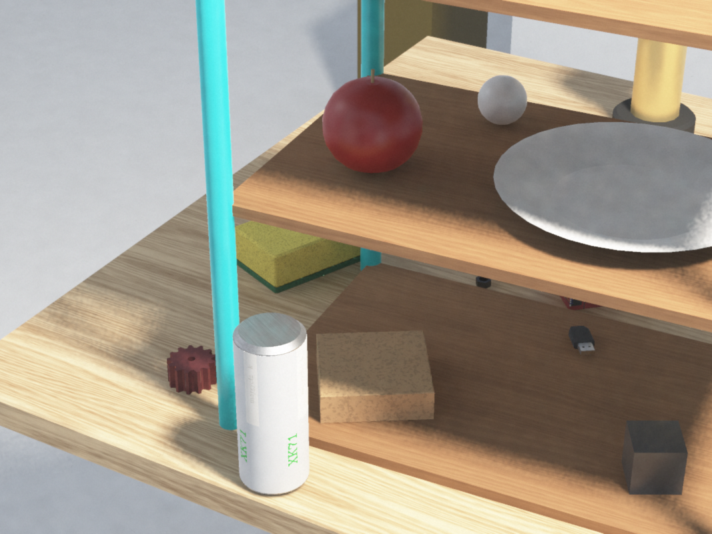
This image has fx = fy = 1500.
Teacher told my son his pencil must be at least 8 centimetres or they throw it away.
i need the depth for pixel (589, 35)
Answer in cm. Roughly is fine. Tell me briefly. Estimated at 264 centimetres.
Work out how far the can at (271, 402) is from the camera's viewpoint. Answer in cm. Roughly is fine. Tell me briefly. 108 centimetres, roughly.
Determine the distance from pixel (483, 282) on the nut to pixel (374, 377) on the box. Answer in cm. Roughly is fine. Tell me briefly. Straight line: 22 centimetres.
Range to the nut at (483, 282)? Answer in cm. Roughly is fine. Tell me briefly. 137 centimetres, roughly.
